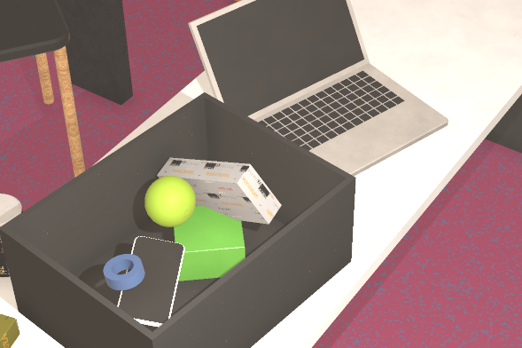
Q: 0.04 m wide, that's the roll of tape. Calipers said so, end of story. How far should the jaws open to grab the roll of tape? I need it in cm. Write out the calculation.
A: True size = 4.0 cm (given)
There's nothing to calculate: the width is 4.0 cm.
